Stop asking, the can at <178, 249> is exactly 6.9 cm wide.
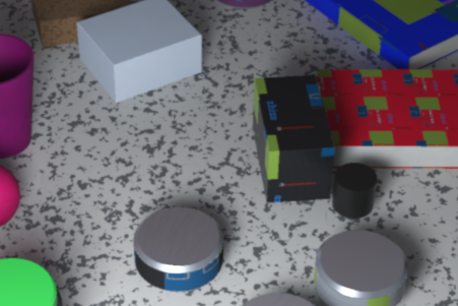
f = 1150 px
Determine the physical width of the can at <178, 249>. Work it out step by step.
Physical size ≈ 6.9 cm (your figure)
There's nothing to calculate: the width is 6.9 cm.
